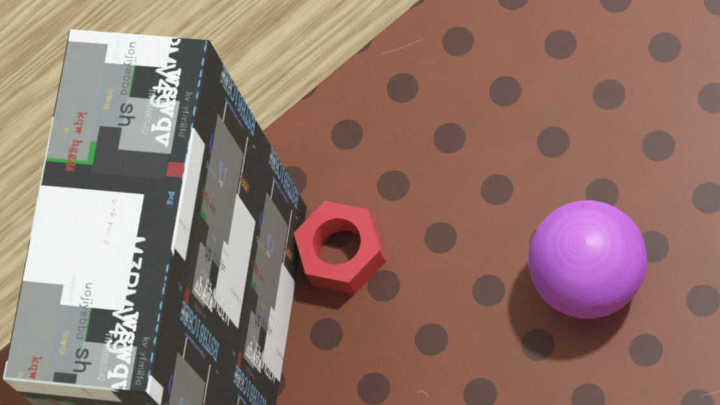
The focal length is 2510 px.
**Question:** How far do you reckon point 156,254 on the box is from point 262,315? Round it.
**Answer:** 17 cm.

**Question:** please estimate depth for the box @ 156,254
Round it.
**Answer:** 103 cm.

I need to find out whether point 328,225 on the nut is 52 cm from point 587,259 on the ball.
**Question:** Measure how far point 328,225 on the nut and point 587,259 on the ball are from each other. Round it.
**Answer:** 14 cm.

